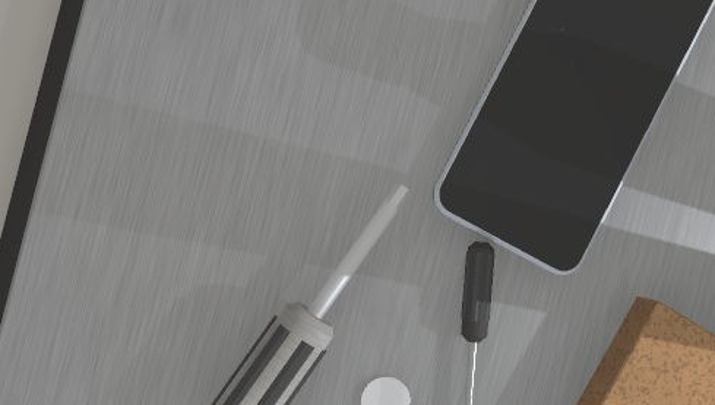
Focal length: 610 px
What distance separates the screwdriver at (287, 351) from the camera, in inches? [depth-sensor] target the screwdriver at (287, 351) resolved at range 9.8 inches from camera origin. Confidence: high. 9.8 inches
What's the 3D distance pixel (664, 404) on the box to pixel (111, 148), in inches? 10.5 inches
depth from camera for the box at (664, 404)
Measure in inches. 10.2 inches
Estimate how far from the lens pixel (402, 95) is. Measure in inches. 11.1 inches
